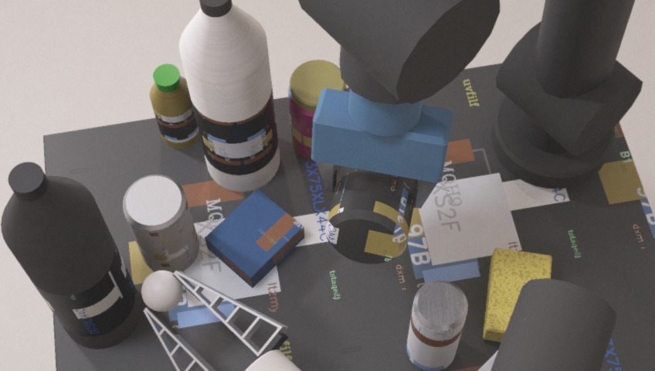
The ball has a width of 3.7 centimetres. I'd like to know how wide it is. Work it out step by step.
Real span = 3.7 cm (as stated)
There's nothing to calculate: the width is 3.7 cm.
